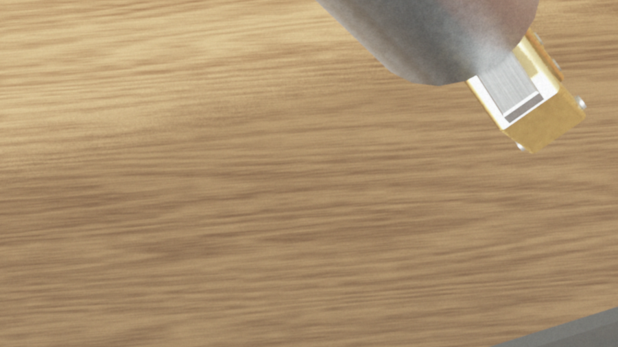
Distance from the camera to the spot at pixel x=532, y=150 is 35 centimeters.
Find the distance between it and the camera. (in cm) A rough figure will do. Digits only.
35
